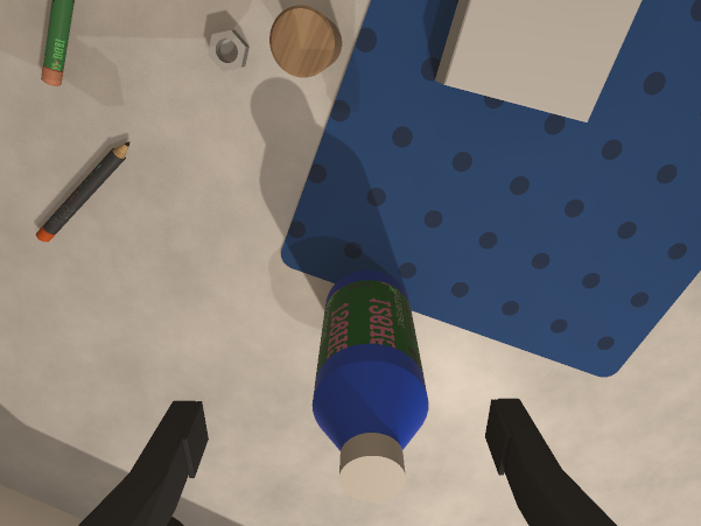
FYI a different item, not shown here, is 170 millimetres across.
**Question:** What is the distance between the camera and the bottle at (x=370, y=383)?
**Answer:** The bottle at (x=370, y=383) sits 225 millimetres from the camera.

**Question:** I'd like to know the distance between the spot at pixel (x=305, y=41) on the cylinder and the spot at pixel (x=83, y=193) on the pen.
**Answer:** Straight-line distance, the spot at pixel (x=305, y=41) on the cylinder to the spot at pixel (x=83, y=193) on the pen: 195 millimetres.

